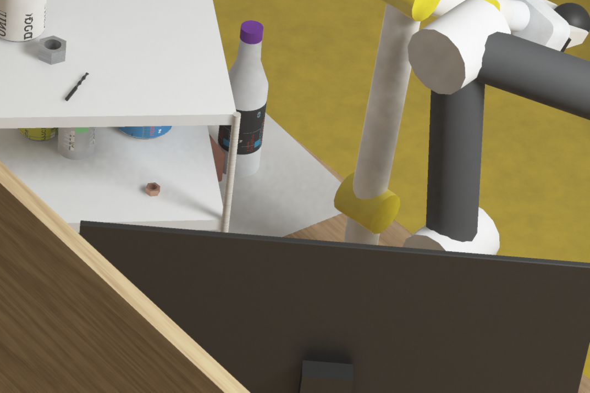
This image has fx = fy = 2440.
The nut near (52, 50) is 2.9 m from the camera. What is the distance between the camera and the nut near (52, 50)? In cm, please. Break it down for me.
Depth ≈ 290.0 cm (your figure)
So the depth is 290.0 cm.
